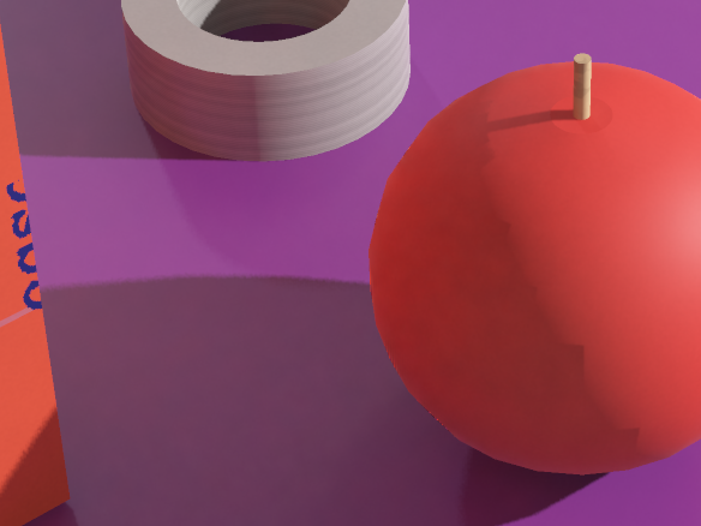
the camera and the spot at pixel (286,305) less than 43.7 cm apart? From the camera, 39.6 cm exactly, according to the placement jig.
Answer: Yes
